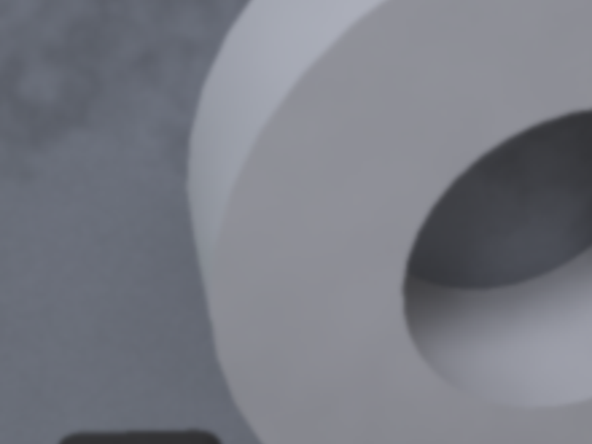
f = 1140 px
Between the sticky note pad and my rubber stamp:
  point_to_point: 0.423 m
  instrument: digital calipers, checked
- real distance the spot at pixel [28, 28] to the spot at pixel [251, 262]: 0.029 m
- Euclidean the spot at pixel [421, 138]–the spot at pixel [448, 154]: 0.003 m
